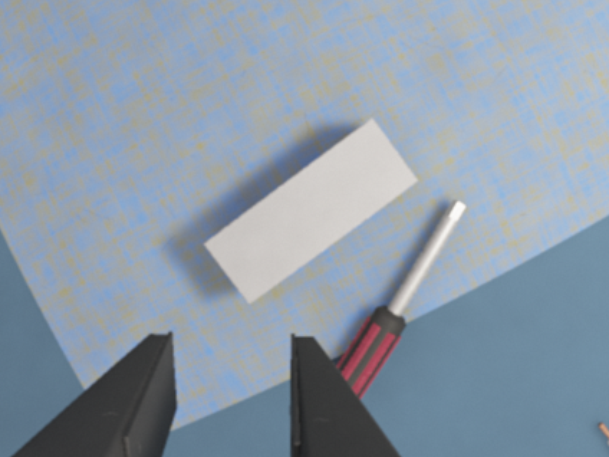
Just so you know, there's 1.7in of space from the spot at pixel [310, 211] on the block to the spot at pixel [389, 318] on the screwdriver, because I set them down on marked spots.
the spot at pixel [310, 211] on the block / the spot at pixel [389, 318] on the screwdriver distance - 1.7in
